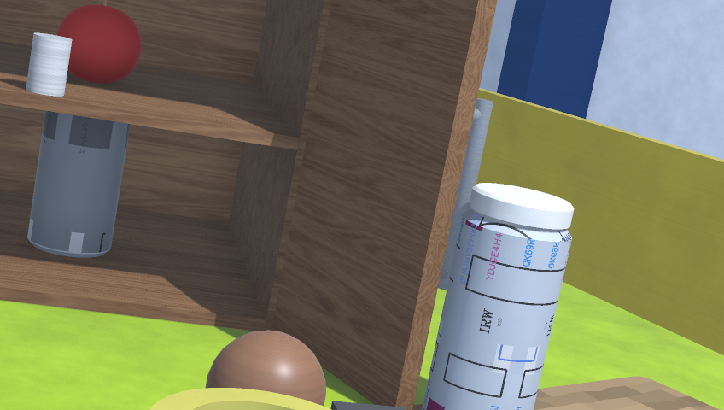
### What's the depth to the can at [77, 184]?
96 cm

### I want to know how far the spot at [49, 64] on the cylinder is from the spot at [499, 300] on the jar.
34.8 cm

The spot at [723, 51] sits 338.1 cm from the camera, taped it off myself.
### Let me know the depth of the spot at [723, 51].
338.1 cm

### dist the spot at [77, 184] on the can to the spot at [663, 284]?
61.1 cm

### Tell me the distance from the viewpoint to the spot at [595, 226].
136.4 cm

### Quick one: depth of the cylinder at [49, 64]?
89.4 cm

